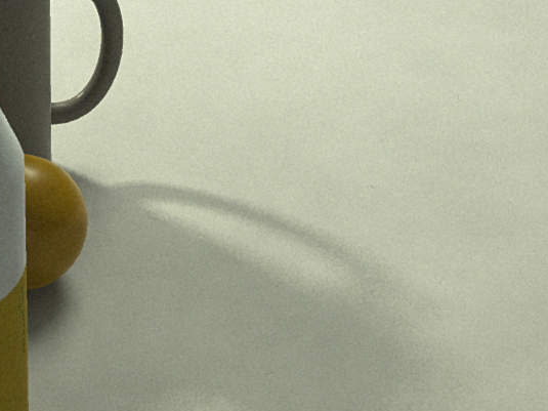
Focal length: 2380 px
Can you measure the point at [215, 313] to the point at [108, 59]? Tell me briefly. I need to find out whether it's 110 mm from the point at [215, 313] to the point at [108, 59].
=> That's roughly 138 mm.
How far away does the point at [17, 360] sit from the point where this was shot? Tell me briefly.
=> Roughly 757 mm.
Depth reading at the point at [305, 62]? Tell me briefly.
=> Roughly 1164 mm from the viewpoint.
